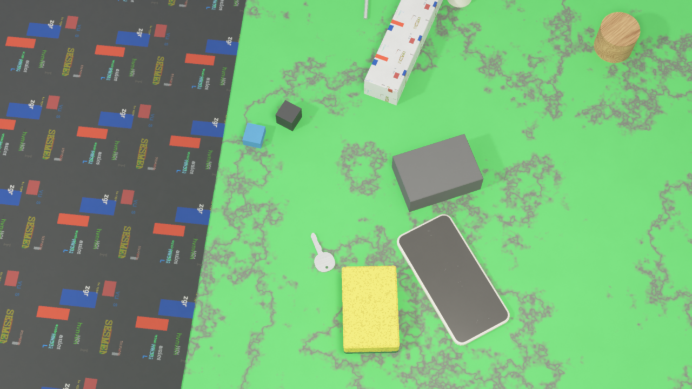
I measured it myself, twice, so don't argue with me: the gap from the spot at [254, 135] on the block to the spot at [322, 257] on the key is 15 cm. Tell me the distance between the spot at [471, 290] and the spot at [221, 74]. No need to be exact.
Roughly 88 cm

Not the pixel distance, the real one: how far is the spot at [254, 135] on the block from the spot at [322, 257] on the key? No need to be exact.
15 cm

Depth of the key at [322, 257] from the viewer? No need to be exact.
Roughly 112 cm

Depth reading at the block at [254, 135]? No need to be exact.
Roughly 116 cm

